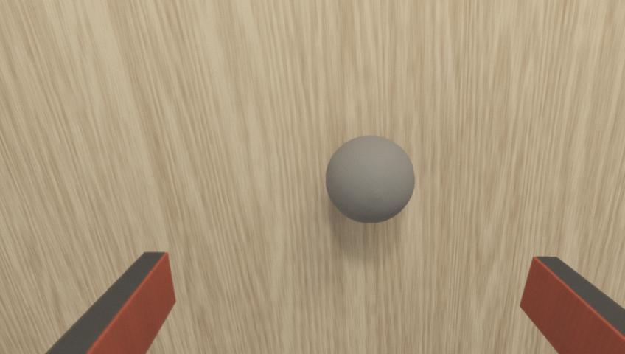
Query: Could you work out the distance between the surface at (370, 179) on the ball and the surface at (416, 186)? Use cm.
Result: 5.6
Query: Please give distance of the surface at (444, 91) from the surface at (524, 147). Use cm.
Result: 5.5
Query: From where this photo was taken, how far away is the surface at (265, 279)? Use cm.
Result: 20.4
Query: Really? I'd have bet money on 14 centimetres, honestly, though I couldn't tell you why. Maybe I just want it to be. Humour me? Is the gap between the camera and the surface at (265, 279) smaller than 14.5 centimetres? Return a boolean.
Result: false
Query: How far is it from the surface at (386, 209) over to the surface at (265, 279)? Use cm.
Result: 10
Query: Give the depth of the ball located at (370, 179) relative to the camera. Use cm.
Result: 13.9
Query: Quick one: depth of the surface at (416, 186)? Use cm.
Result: 18.4
